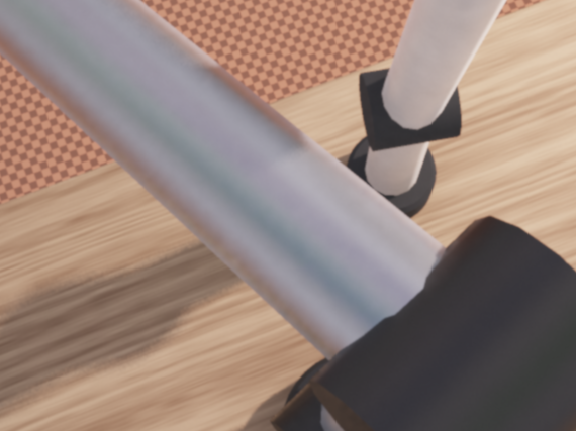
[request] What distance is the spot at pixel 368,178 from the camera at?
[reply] 101.6 centimeters
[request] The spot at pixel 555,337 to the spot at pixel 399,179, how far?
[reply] 49.3 centimeters
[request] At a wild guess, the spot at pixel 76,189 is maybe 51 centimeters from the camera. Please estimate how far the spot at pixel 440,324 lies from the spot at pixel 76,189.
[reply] 61.4 centimeters
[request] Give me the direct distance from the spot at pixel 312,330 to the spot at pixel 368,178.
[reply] 48.2 centimeters
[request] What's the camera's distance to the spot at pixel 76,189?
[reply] 105.7 centimeters
